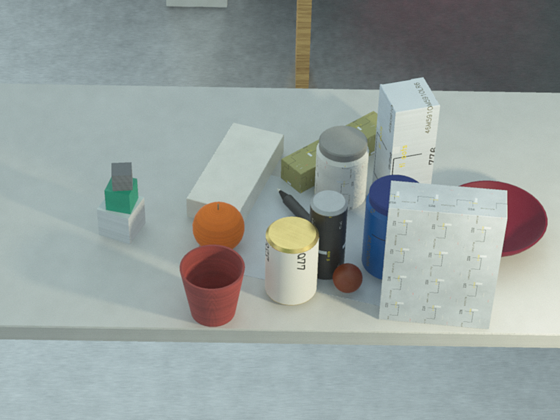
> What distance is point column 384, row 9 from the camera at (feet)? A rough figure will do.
~13 feet.
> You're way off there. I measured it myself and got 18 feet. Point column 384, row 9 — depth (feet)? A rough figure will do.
18 feet.
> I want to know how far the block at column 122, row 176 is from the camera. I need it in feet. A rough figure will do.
~9 feet.
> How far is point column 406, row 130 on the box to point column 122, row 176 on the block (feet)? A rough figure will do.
~2 feet.
